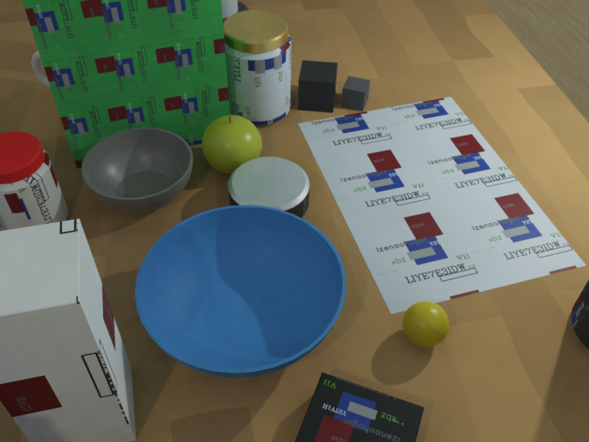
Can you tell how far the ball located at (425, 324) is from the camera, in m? 0.518
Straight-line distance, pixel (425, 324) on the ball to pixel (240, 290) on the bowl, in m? 0.174
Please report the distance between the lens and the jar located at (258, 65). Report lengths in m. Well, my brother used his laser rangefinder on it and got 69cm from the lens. 0.69
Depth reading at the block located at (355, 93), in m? 0.767
